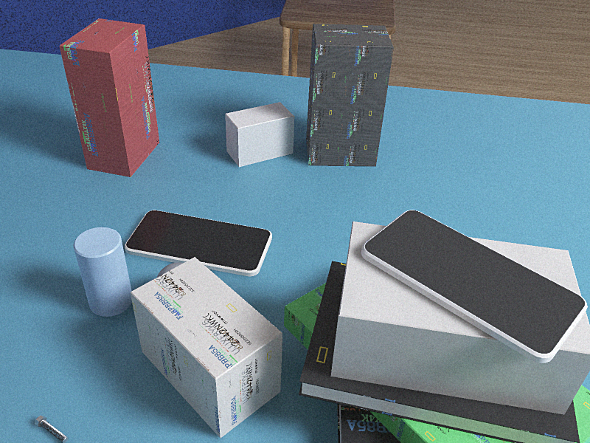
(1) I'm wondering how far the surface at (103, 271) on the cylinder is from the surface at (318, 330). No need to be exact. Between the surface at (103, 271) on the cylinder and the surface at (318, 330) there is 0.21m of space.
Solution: 0.21m
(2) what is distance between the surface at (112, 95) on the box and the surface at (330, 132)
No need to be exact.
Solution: 0.28m
